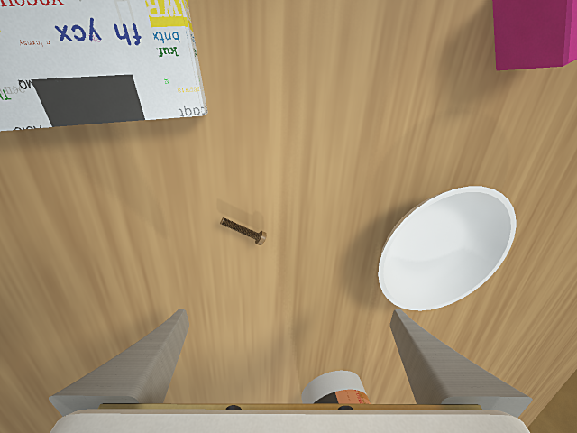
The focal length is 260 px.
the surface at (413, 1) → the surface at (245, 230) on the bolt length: 12.3 centimeters
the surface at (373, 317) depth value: 18.8 centimeters
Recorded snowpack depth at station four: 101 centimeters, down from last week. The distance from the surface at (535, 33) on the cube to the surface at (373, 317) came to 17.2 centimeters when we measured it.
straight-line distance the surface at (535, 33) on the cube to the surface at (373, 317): 17.2 centimeters
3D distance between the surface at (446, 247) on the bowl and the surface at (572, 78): 10.6 centimeters
